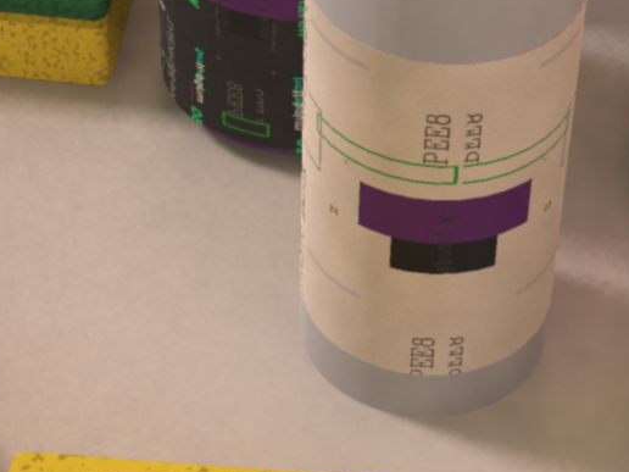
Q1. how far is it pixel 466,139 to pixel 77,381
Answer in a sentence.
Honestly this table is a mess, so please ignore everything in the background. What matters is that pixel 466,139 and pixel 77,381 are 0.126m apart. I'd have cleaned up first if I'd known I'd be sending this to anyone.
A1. No need to estimate: it's 0.126m.

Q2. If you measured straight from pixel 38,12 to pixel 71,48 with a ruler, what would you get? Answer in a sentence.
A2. I get 0.014m.

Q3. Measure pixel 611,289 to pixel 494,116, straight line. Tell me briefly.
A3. Straight line: 0.11m.

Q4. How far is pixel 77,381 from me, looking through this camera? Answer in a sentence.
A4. The depth is 0.596m.

